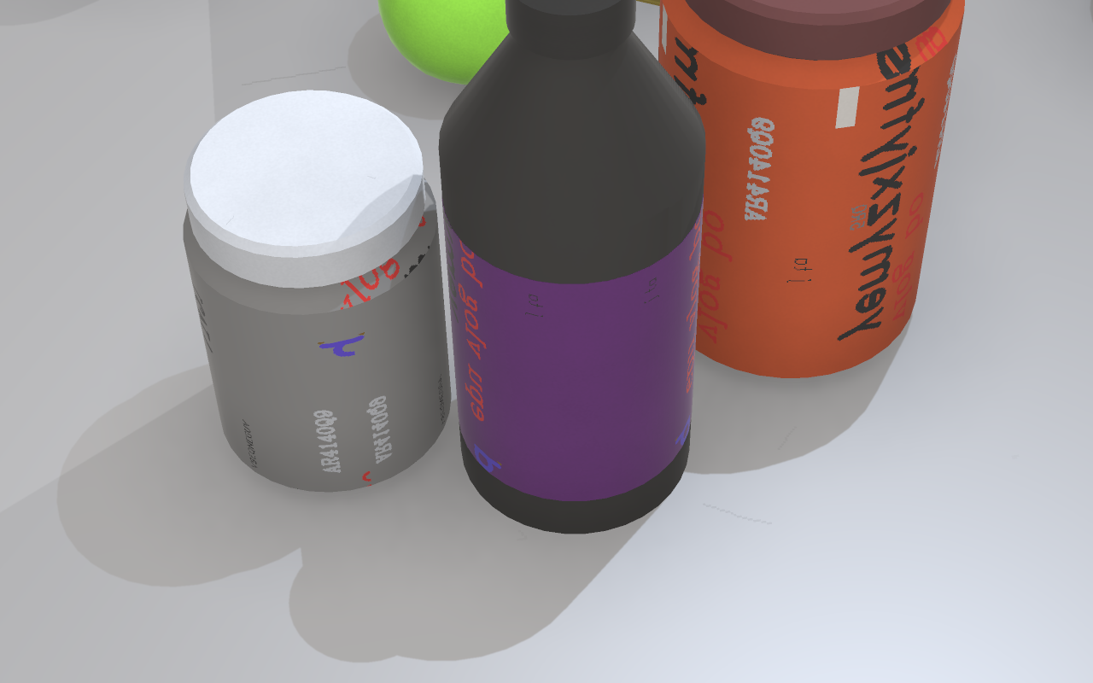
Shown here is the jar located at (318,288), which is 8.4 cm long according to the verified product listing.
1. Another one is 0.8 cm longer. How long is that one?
9.2 cm
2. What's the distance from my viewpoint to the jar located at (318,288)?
40.4 cm
